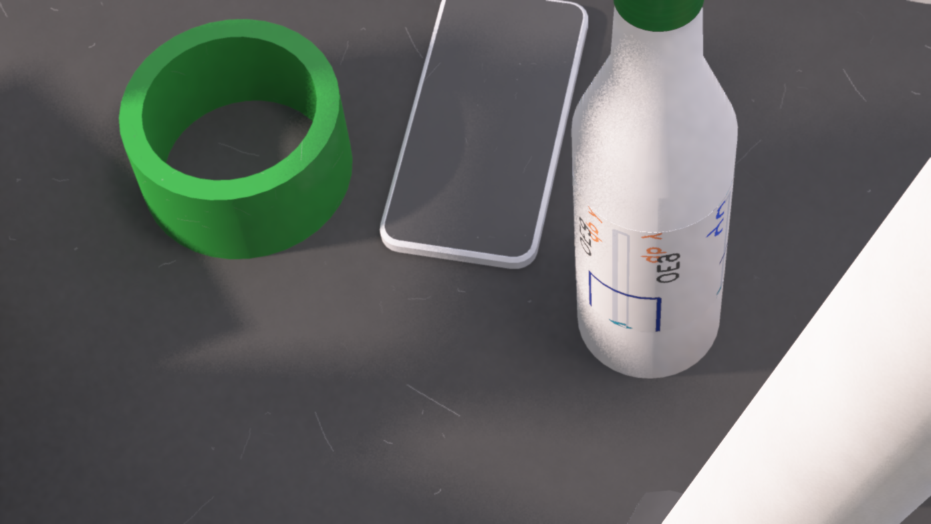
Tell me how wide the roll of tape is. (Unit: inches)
3.6
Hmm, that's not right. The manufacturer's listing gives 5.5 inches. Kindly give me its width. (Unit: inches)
5.5
